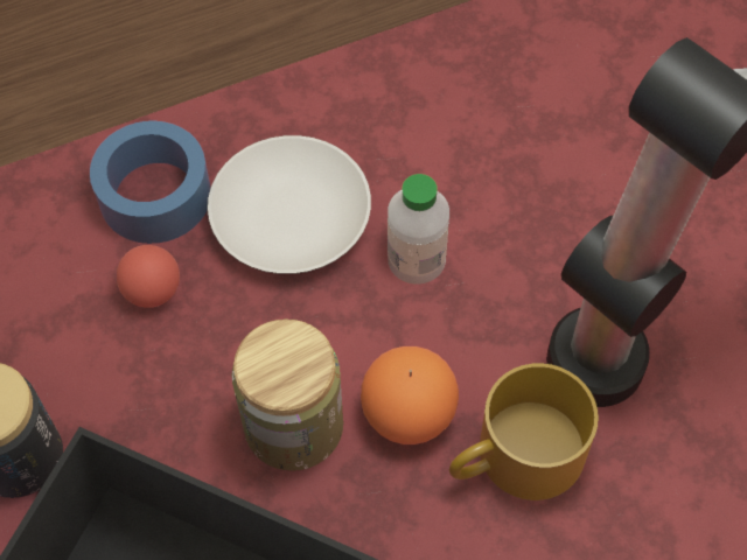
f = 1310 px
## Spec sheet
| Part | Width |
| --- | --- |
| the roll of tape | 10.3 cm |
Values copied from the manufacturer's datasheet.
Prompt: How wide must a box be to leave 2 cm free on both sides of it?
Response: Going by the figure you gave, it's 14.3 cm.

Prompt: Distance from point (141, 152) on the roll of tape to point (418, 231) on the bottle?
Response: It comes to 29.9 cm.

